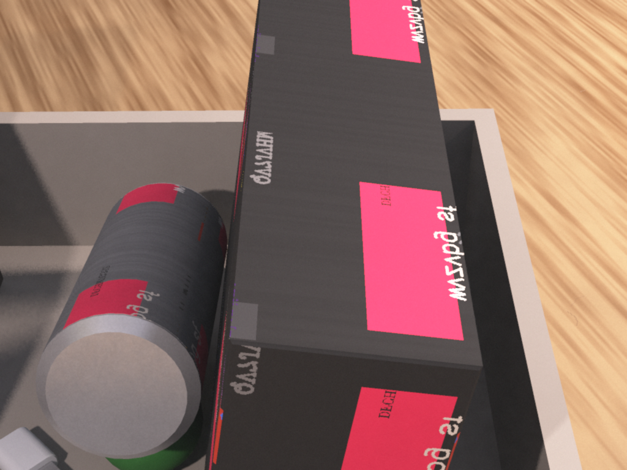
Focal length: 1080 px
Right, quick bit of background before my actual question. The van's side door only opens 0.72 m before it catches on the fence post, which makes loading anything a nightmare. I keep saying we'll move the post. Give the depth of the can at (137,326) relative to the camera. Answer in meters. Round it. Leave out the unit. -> 0.34
